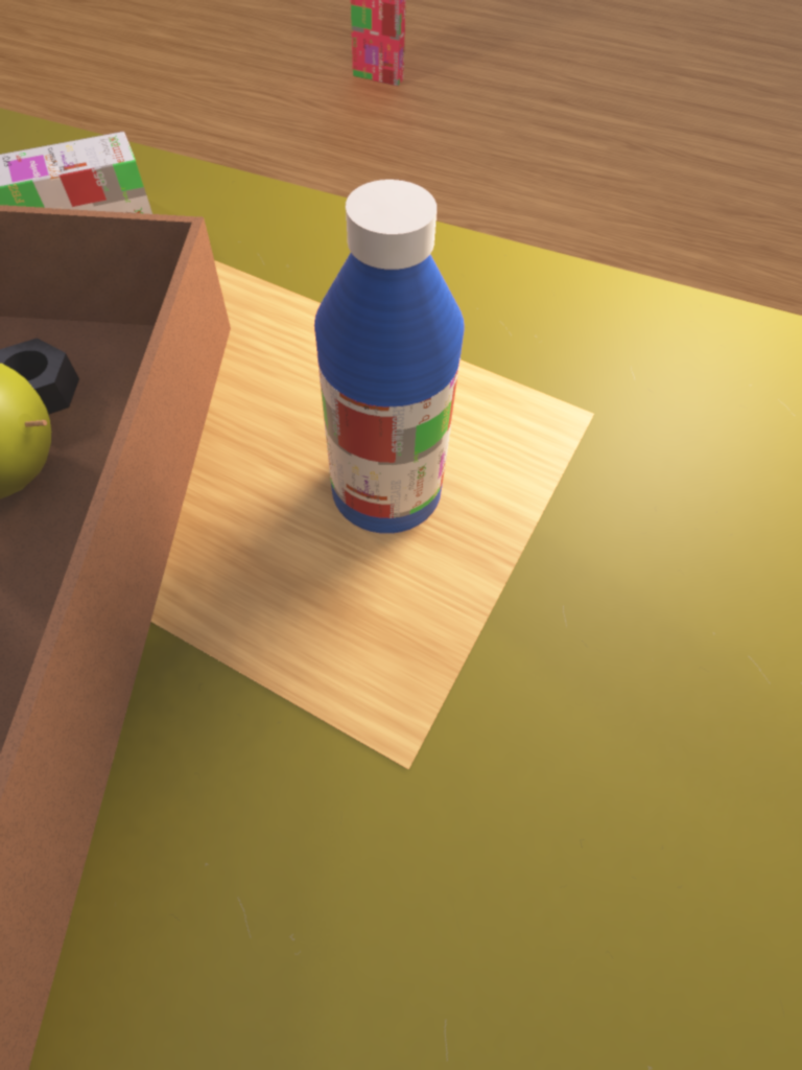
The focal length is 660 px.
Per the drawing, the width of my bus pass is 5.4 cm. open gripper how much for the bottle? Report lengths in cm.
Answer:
5.6 cm
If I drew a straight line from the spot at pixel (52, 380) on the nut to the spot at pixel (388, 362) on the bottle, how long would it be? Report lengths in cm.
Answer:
21.7 cm
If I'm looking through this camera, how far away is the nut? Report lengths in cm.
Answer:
35.5 cm
